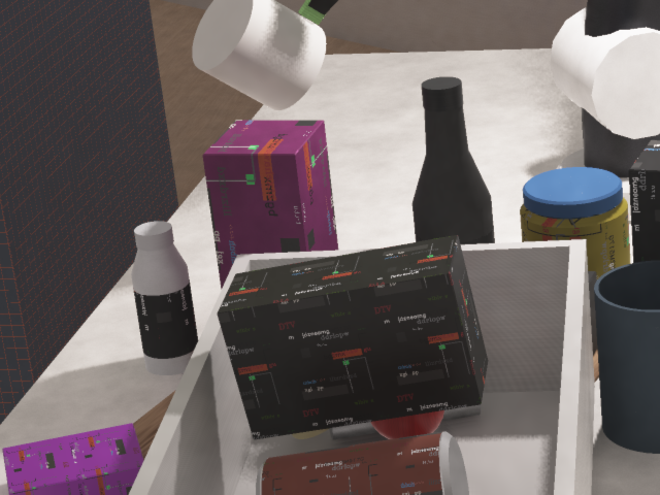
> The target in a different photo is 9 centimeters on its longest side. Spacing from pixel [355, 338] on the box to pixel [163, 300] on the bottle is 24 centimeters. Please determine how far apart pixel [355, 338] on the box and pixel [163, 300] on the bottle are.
24 centimeters
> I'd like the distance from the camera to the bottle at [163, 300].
~115 centimeters
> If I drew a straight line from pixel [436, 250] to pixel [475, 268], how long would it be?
~12 centimeters
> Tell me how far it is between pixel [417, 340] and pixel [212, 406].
~12 centimeters
